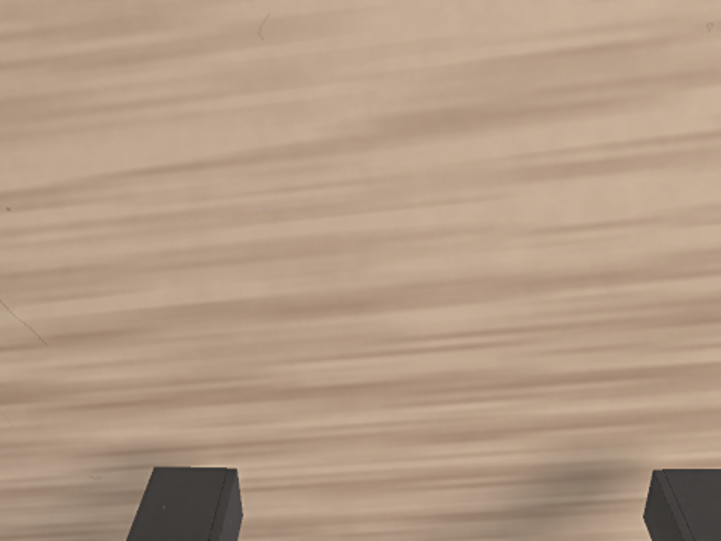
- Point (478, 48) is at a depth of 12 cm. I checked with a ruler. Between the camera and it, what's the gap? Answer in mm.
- 120 mm
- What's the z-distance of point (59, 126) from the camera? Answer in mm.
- 131 mm
